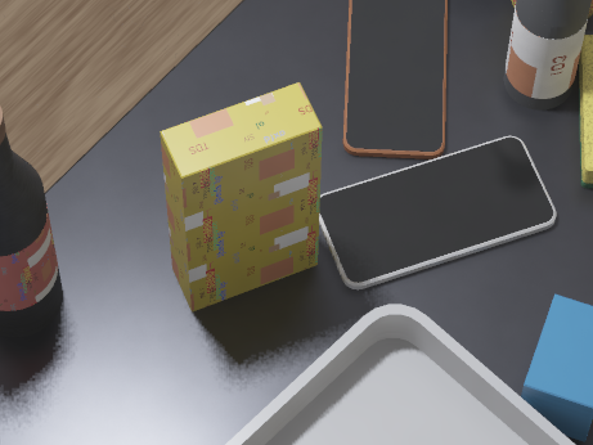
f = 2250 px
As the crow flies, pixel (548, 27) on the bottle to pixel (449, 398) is 0.25 meters.
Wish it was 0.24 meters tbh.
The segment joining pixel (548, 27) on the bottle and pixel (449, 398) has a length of 0.25 meters.
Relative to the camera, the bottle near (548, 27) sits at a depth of 1.47 meters.
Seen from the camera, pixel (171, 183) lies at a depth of 1.37 meters.
